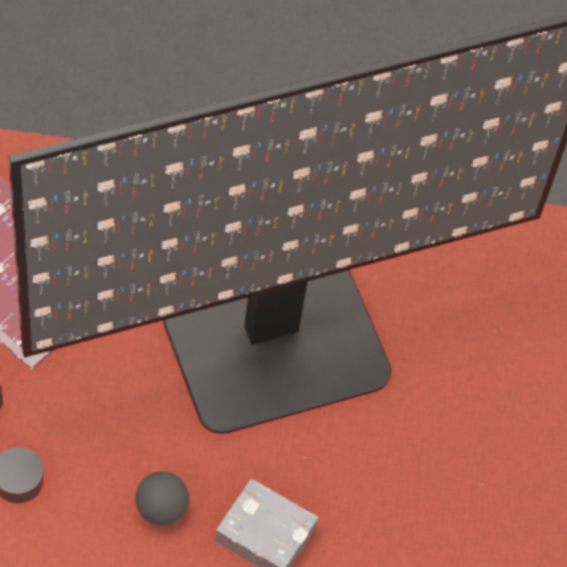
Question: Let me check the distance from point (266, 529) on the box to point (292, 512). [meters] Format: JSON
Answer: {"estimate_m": 0.03}

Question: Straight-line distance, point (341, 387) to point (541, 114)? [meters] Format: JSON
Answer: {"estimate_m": 0.39}

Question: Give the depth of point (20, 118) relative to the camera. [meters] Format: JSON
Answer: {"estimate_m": 3.27}

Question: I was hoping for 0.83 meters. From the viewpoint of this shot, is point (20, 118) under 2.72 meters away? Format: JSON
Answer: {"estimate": false}

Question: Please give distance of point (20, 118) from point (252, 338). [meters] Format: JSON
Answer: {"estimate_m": 1.19}

